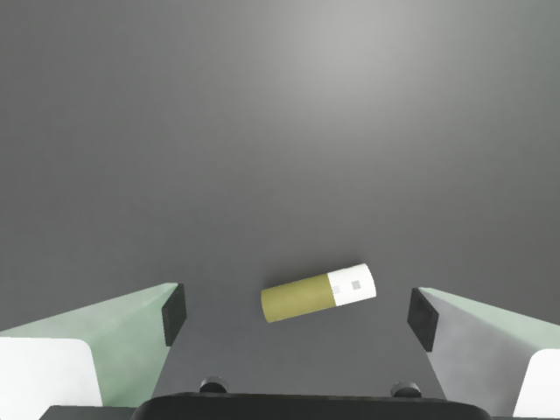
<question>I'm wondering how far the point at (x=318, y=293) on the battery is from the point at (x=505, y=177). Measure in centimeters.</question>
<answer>13.5 cm</answer>
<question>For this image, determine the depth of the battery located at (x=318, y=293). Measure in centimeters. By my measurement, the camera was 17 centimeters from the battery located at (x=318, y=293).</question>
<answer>17 cm</answer>
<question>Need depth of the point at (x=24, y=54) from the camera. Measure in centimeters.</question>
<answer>15.6 cm</answer>
